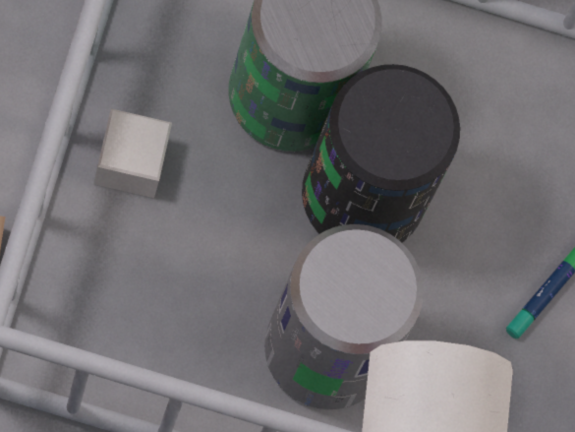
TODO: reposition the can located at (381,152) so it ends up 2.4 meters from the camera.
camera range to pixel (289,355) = 1.9 meters
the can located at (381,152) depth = 1.9 meters
